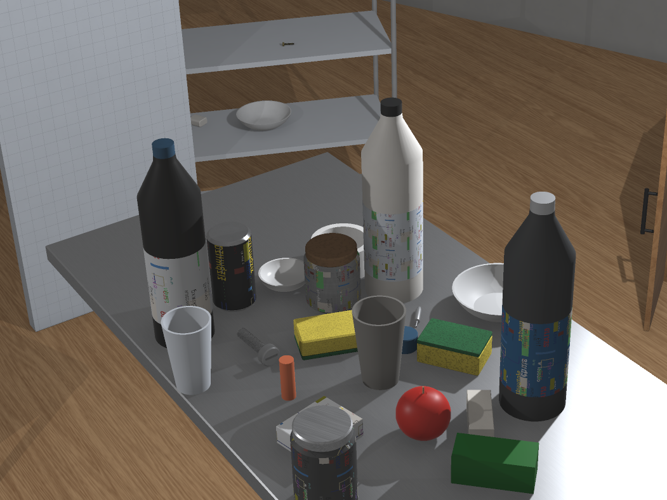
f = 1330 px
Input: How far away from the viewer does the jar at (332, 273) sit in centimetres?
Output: 193 cm
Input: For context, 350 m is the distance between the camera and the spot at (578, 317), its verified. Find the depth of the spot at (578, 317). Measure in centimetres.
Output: It looks closer to 351 cm, so I'd double-check that 350 m.
